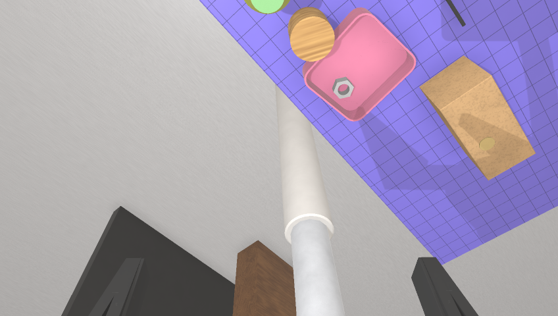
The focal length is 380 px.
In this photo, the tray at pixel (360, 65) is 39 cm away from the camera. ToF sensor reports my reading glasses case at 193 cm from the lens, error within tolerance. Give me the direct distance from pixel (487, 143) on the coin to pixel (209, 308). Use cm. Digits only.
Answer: 122.2
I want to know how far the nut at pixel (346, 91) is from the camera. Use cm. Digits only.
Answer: 40
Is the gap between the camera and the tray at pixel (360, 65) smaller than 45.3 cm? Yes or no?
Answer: Yes.
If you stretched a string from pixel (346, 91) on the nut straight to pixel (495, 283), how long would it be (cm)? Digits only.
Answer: 160.6
